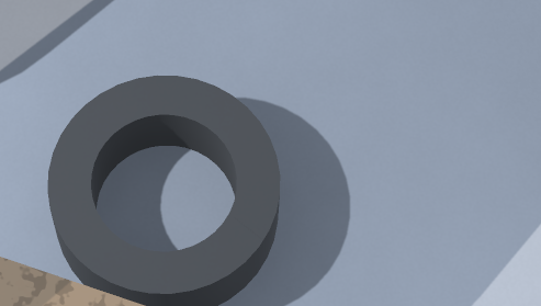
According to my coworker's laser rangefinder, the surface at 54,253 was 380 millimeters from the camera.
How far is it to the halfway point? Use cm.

19 centimeters.

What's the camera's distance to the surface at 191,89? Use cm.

37.5 centimeters.

